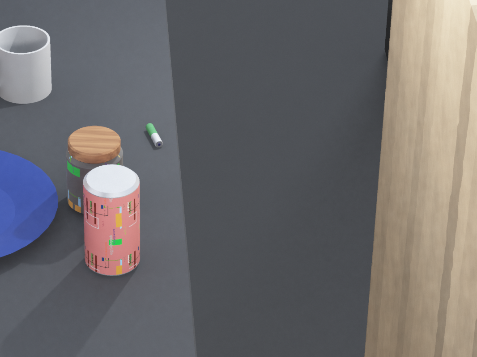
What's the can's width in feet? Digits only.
0.2
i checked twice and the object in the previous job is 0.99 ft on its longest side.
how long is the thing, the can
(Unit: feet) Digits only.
0.4
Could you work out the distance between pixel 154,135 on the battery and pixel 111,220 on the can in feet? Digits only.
1
